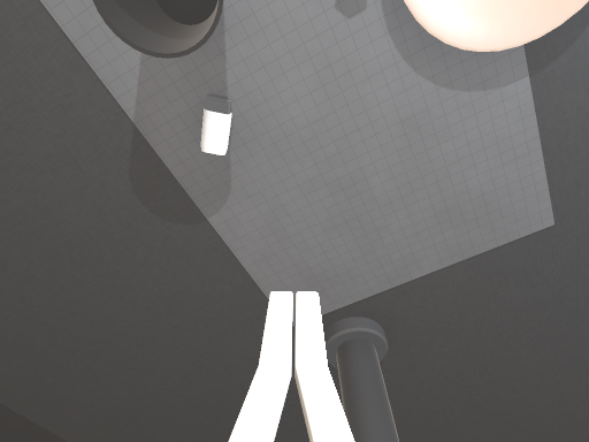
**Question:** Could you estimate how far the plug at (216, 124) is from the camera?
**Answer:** about 33.9 cm

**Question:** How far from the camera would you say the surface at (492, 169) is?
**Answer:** about 38.7 cm

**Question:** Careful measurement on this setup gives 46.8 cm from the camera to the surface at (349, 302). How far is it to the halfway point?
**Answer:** 23.4 cm

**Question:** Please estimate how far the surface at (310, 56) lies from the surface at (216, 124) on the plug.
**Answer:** about 10.1 cm

